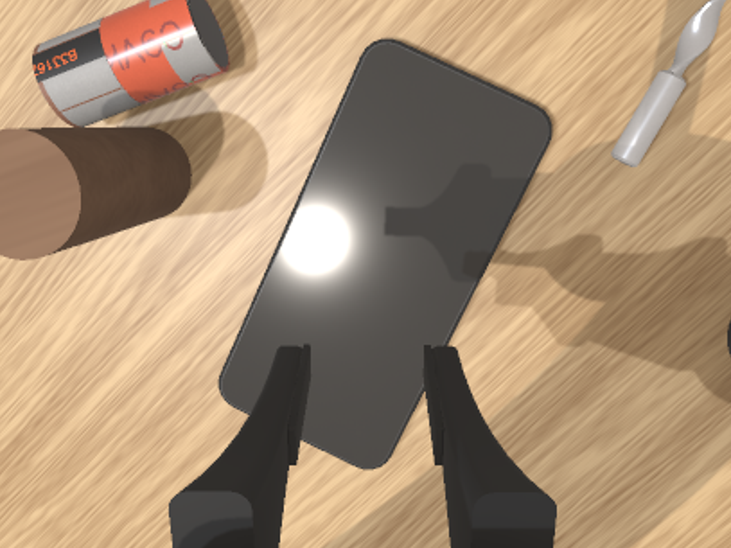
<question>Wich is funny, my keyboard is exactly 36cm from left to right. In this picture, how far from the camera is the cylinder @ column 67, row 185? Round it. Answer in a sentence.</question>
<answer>The cylinder @ column 67, row 185 is at a depth of 20cm.</answer>
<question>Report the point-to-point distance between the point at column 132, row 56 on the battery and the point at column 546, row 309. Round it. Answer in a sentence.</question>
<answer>The vector from the point at column 132, row 56 on the battery to the point at column 546, row 309 has a length of 18cm.</answer>
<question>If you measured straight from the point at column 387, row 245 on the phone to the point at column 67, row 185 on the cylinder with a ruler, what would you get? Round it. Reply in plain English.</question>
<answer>Straight-line distance, the point at column 387, row 245 on the phone to the point at column 67, row 185 on the cylinder: 12cm.</answer>
